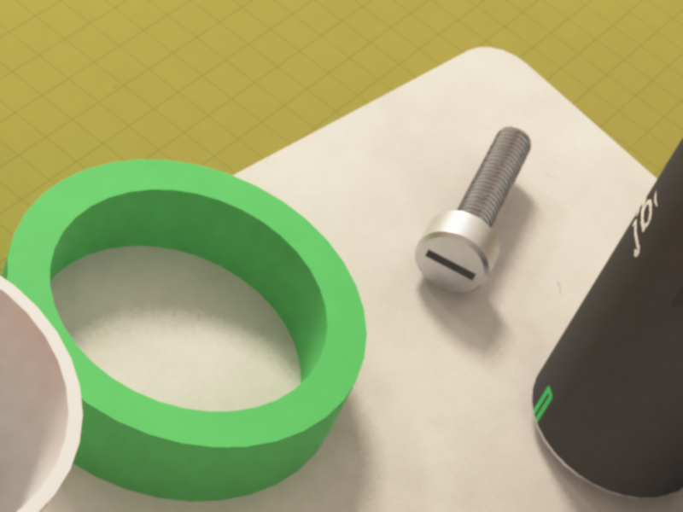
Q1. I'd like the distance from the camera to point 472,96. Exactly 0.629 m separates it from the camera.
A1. It's 0.629 m.

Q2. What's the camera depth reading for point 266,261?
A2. The camera is 0.546 m from point 266,261.

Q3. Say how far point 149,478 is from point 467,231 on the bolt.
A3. Straight line: 0.114 m.

